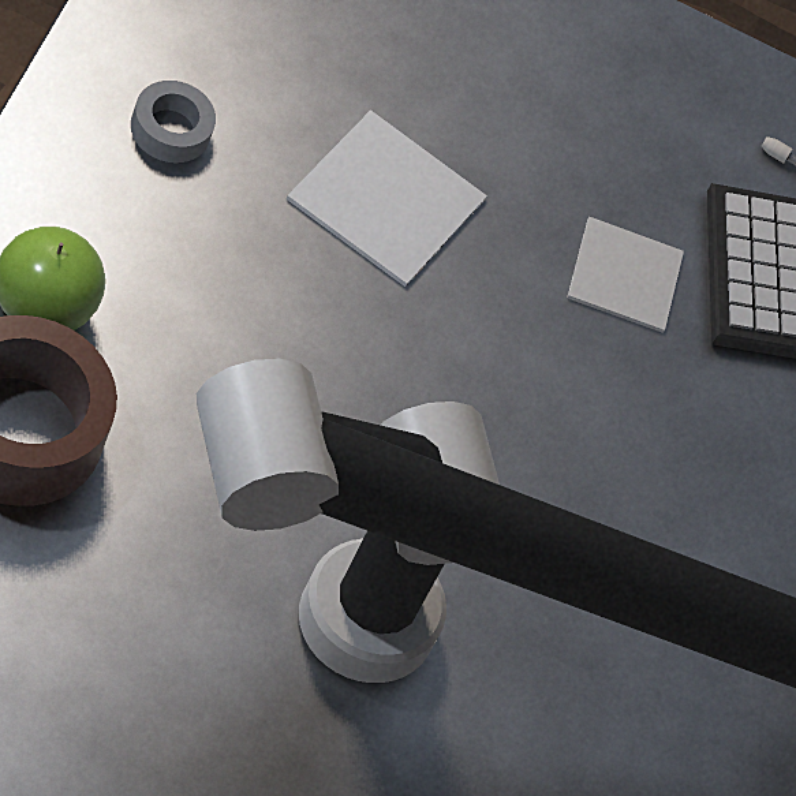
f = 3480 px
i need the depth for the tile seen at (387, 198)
2.36 metres.
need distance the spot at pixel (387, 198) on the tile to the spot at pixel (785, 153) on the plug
0.31 metres.
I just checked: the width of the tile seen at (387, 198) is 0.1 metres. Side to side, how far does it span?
0.1 metres.
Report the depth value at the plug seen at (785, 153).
2.5 metres.
